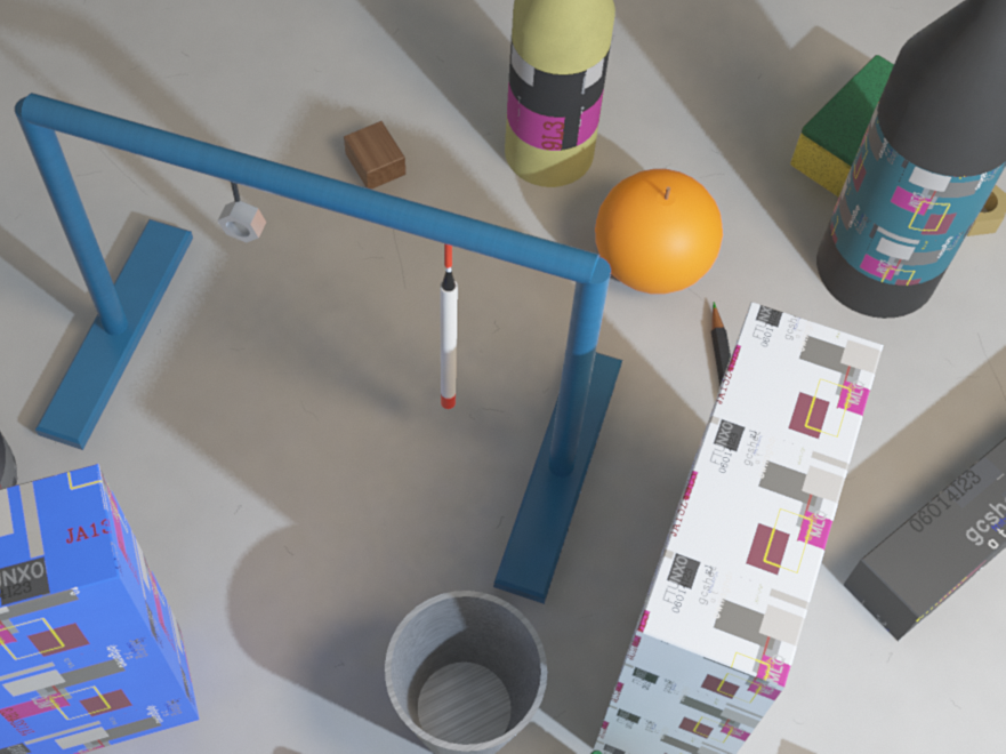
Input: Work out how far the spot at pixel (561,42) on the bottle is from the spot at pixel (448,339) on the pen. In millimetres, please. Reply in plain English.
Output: Somewhere around 200 mm.
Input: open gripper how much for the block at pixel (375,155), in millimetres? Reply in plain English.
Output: Something like 32 mm.
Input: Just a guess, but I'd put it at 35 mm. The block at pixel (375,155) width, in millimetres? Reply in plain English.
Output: My estimate is 32 mm.
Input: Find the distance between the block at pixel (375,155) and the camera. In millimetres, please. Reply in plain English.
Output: 939 mm from the camera.
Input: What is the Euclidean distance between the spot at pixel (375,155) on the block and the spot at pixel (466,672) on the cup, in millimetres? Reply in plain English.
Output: Somewhere around 341 mm.
